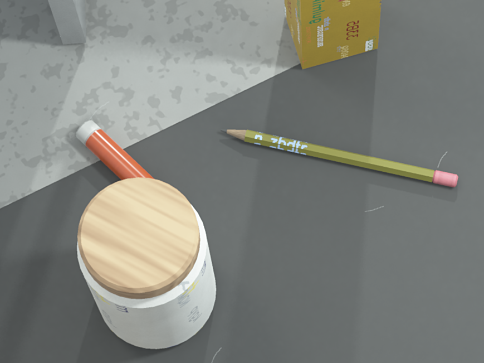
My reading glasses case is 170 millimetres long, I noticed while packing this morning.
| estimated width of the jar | 65 millimetres |
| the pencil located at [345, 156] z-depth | 973 millimetres |
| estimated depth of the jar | 849 millimetres |
